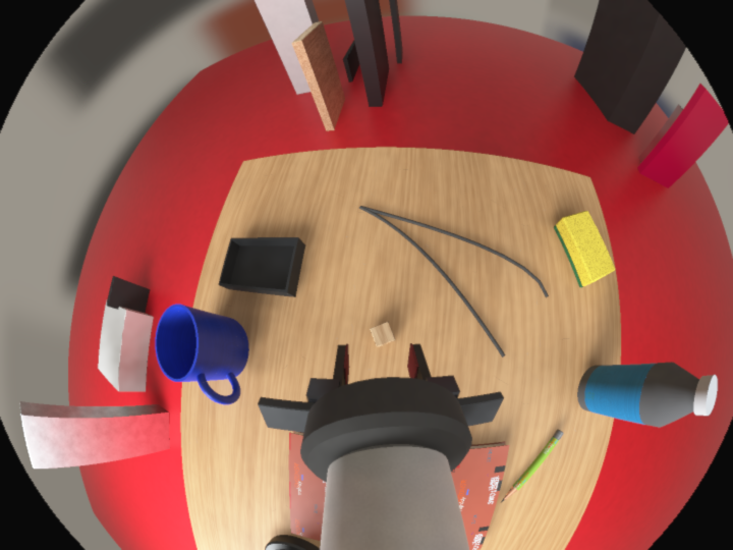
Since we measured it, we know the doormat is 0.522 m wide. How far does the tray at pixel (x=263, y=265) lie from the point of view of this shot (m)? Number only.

0.294

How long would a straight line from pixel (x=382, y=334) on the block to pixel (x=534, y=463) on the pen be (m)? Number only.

0.236

